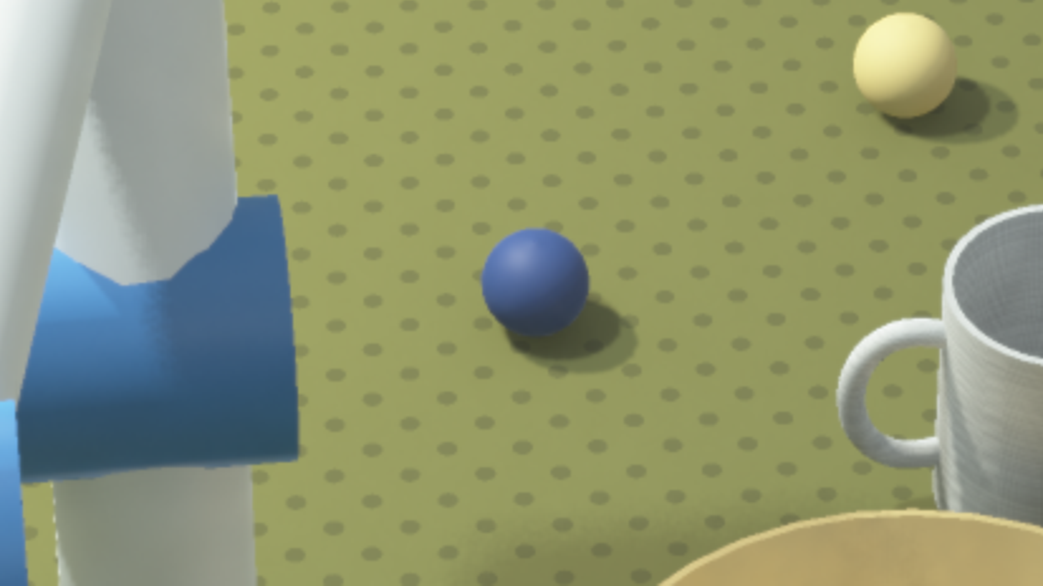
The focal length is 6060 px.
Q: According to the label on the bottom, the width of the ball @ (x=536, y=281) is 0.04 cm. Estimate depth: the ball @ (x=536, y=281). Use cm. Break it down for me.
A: 0.04 cm can't be right, so I'll go by the picture.
True size ≈ 3.8 cm
Opposite edges: (483, 281), (587, 281)
Size in pixels = 587 − 483 = 104 px
Distance = focal length × true size ÷ size in pixels = 6060 × 3.8 ÷ 104 = 221.4 cm
